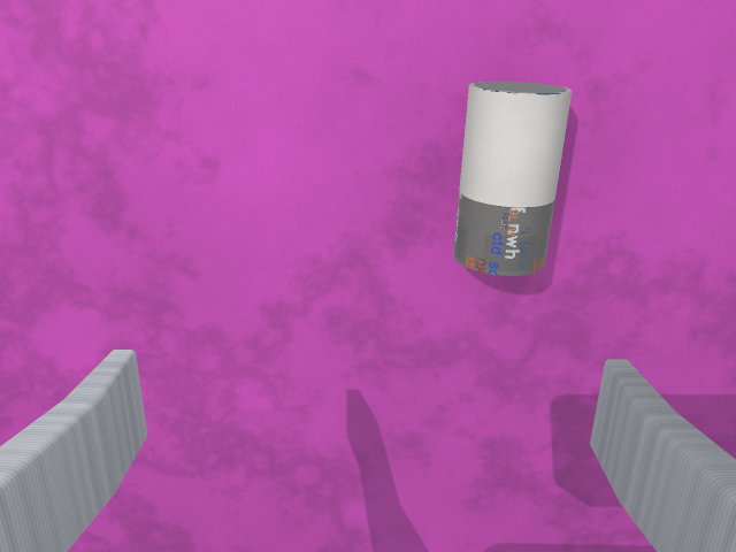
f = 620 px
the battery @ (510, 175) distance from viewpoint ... 20 centimeters
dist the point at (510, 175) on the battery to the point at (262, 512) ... 20.1 centimeters
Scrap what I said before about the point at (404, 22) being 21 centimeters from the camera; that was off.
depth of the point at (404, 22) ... 21.2 centimeters
